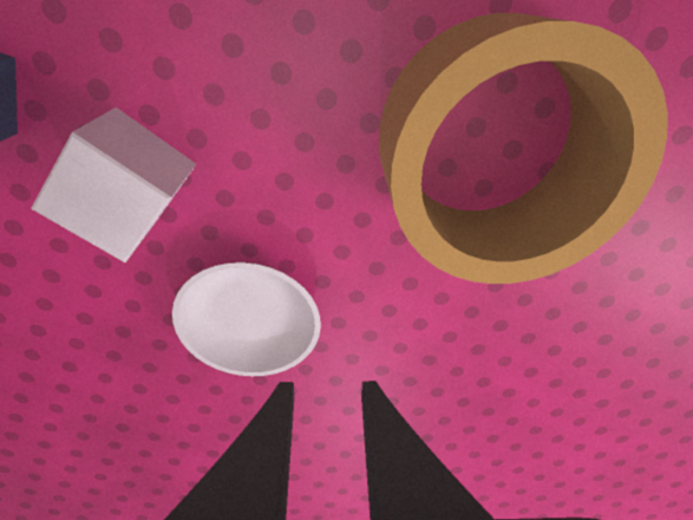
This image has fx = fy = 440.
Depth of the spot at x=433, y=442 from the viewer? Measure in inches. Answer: 12.6
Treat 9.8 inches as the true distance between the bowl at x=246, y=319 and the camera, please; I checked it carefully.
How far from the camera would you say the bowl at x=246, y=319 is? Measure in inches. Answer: 9.8
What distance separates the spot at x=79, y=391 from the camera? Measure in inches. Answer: 11.1
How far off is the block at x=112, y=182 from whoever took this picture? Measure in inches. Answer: 6.5
